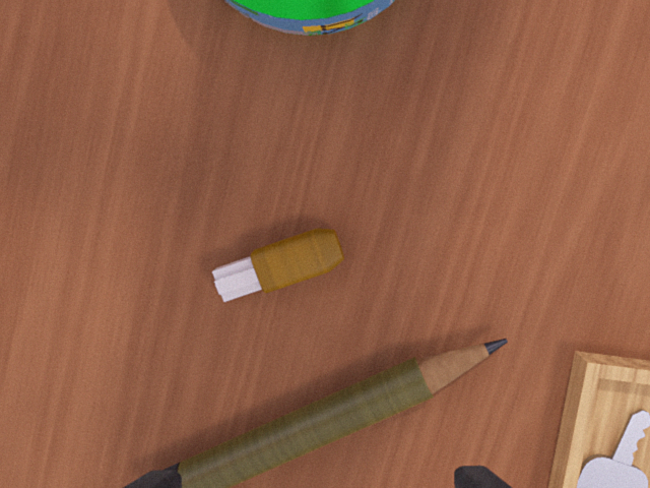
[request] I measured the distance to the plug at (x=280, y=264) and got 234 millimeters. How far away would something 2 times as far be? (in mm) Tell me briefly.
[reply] That would be 468 millimeters.
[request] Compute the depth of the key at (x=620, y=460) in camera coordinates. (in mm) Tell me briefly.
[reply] The distance from the camera to the key at (x=620, y=460) is 249 millimeters.
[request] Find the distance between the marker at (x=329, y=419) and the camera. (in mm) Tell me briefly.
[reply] Seen from the camera, the marker at (x=329, y=419) lies at a depth of 241 millimeters.
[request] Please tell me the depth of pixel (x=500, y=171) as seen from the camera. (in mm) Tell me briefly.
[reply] Along the camera's viewing axis, pixel (x=500, y=171) is 240 millimeters out.
